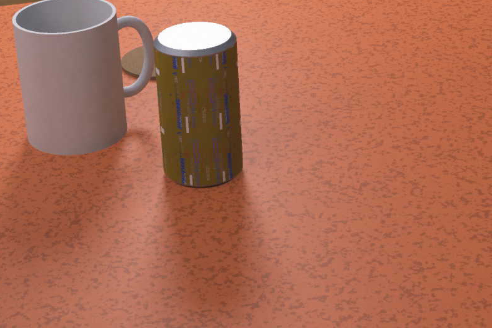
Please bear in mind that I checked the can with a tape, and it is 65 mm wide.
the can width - 65 mm.
